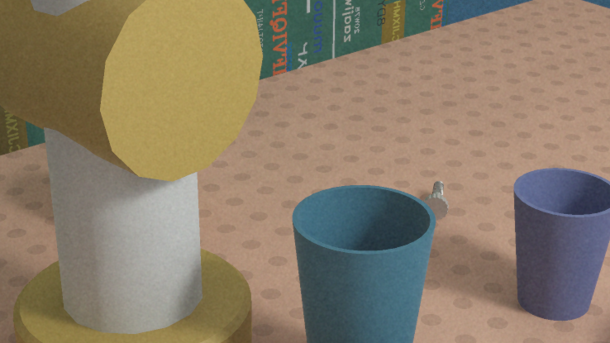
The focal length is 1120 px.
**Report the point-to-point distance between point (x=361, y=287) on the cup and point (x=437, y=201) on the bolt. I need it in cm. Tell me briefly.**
Somewhere around 25 centimeters.

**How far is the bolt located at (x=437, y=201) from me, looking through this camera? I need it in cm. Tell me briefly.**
It's roughly 81 centimeters from the lens.

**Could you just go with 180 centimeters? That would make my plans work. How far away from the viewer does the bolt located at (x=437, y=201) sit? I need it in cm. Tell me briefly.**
Its depth is about 81 centimeters.

